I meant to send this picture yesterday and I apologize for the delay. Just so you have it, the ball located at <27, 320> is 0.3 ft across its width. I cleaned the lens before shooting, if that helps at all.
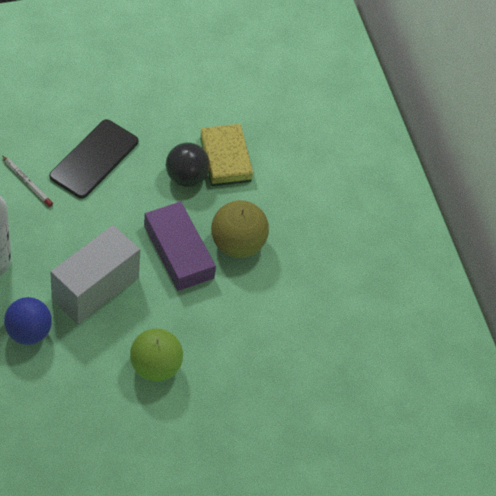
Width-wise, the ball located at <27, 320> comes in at 0.3 ft.
